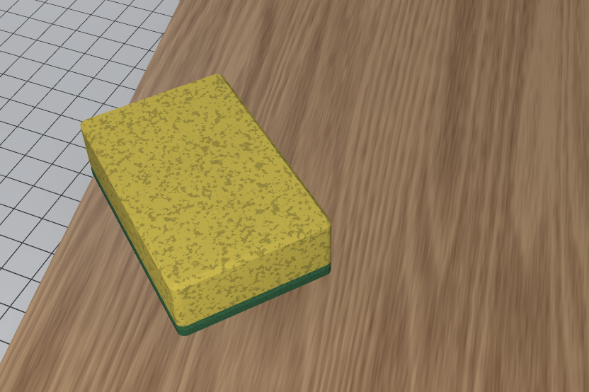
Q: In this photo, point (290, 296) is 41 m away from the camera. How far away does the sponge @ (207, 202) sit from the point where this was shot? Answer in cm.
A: 40.4 cm
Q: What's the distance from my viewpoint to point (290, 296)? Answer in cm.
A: I think there's been a mix-up: it looks like 41.2 cm, not 41 m.
